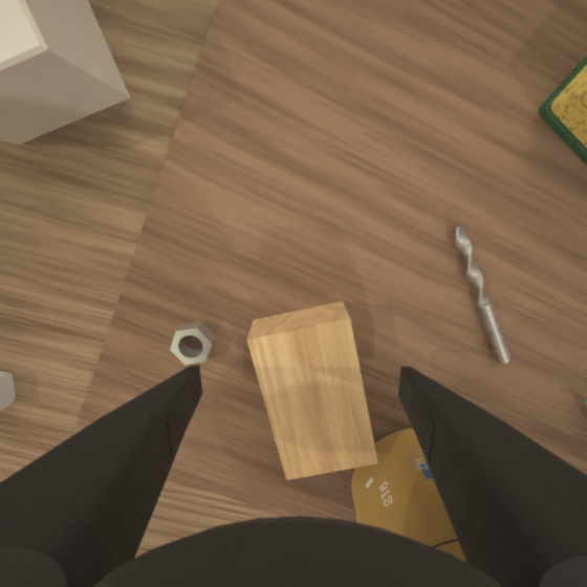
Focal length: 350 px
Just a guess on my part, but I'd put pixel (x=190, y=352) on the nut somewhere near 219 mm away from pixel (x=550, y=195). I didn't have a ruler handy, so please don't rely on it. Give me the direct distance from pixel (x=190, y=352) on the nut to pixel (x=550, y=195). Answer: 166 mm
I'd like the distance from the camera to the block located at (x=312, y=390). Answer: 143 mm
